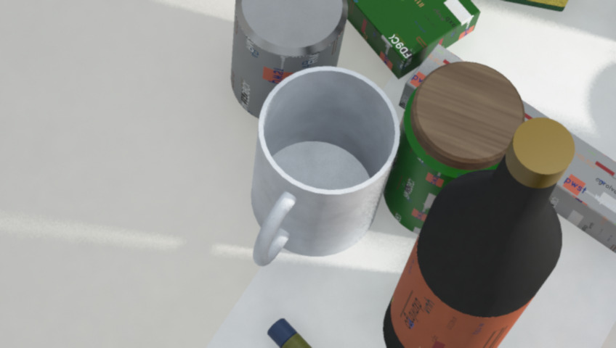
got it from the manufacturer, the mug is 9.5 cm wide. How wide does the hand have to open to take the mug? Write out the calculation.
Real span ~ 9.5 cm (from the question)
So the width is 9.5 cm.
